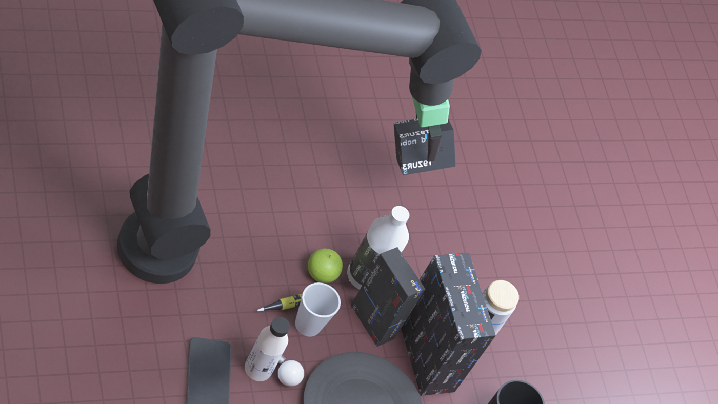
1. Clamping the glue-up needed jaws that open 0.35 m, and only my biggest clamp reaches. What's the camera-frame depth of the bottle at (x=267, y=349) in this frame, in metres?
2.76 m
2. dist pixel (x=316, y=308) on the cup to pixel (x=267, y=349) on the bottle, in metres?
0.19 m
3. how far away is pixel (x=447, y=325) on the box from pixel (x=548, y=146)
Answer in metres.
0.63 m
